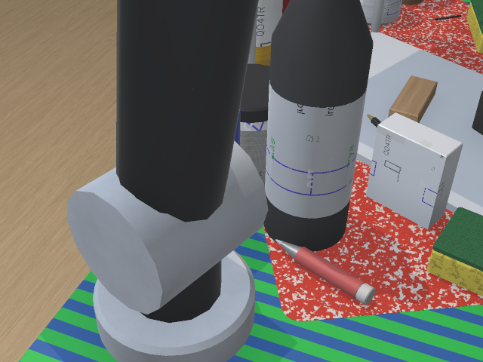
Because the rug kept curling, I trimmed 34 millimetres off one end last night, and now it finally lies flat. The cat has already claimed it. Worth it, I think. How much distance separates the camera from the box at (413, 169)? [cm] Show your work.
True span ≈ 7.5 cm
Edge pixels: (373, 153), (450, 188)
Apparent span = √((450 - 373)² + (188 - 153)²) = 85 px
Focal length ≈ 660 px
Depth = focal length × true span / apparent span = 660 × 7.5 / 85 = 58.2 cm
